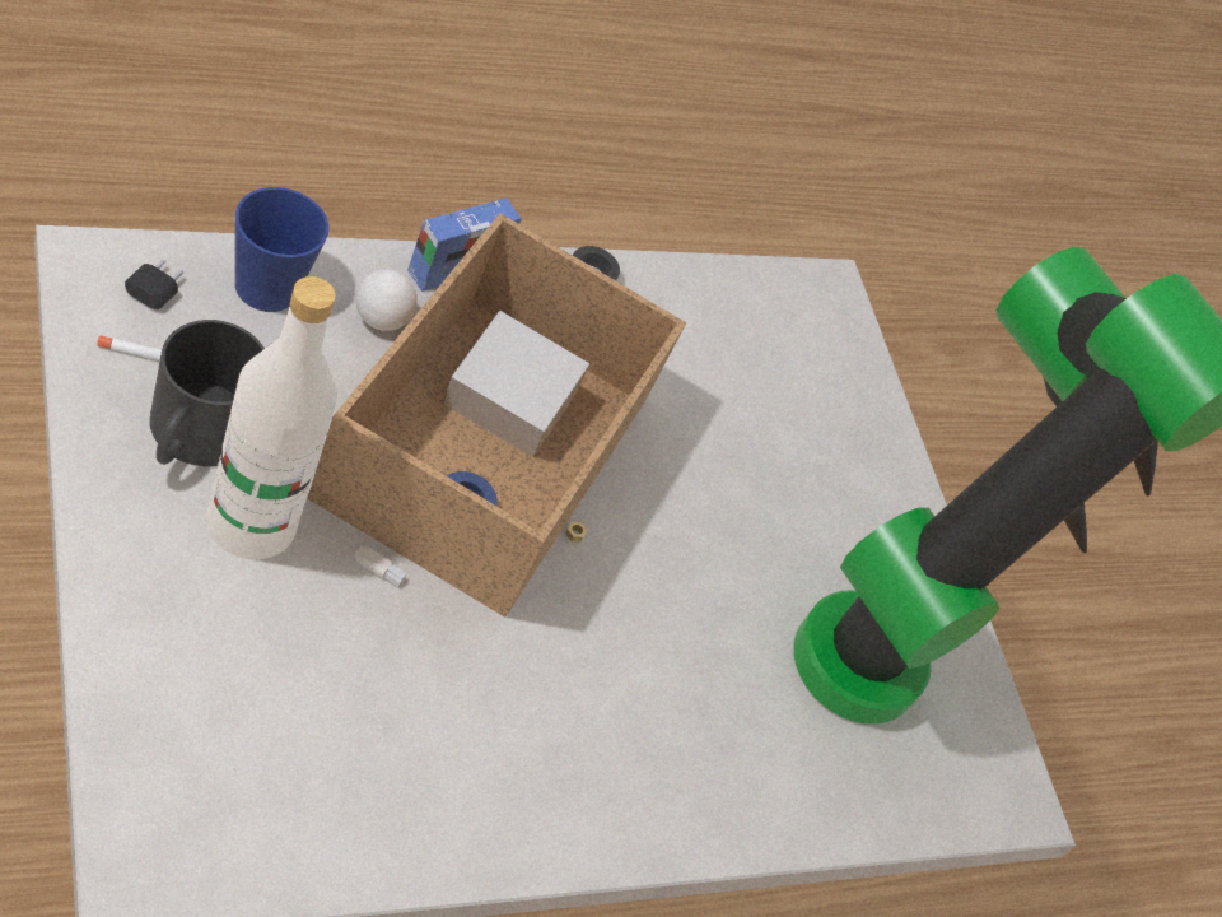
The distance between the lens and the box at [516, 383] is 1.64 m.
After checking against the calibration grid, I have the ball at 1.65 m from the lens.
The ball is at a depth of 1.65 m.
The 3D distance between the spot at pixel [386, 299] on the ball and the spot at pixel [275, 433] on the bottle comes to 0.31 m.
